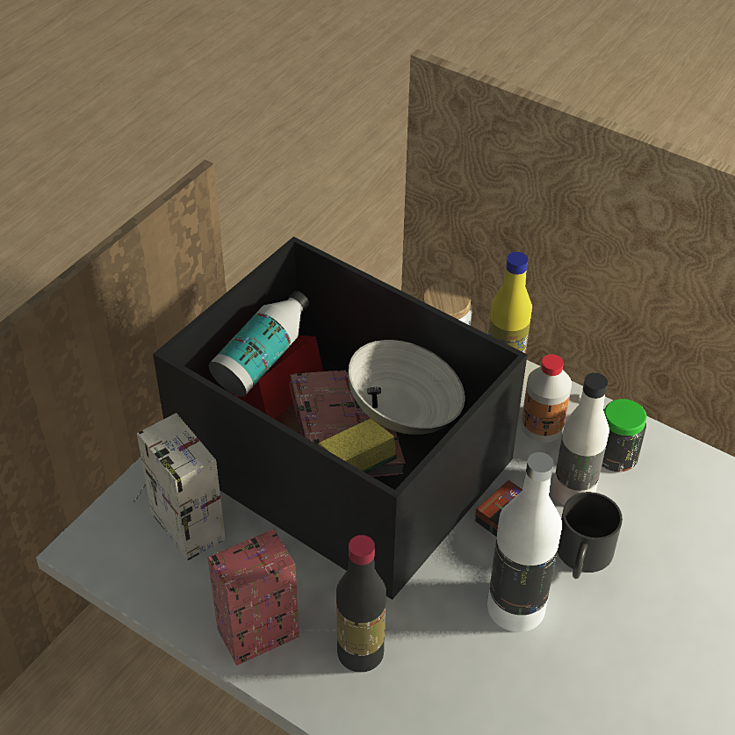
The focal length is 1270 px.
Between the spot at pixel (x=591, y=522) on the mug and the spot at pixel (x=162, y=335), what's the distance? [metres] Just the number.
0.88
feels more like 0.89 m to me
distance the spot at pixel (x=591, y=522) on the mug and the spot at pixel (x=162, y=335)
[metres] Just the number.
0.88
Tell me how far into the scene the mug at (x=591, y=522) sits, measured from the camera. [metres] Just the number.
1.77
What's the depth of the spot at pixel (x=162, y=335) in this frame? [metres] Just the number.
2.26
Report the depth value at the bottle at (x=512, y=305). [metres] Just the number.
1.85
